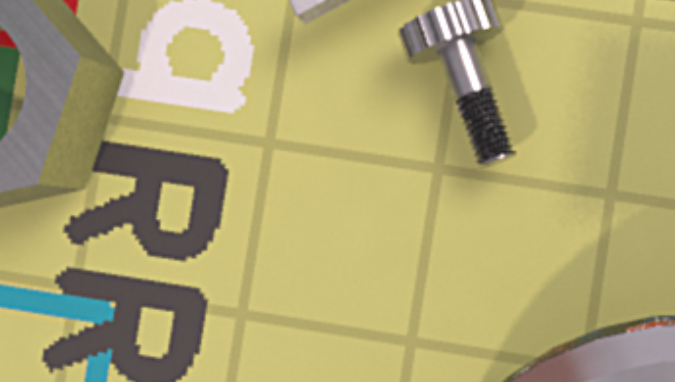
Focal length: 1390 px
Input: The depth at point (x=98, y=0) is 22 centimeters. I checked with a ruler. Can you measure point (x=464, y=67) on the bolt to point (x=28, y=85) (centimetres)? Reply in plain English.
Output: Going straight from point (x=464, y=67) on the bolt to point (x=28, y=85) covers 6.1 centimeters.
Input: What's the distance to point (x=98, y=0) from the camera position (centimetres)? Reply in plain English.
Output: The camera sees point (x=98, y=0) at a depth of 22 centimeters.
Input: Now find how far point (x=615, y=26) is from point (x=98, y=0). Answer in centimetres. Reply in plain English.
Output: Measured in 3D, the distance from point (x=98, y=0) to point (x=615, y=26) is 7.9 centimeters.
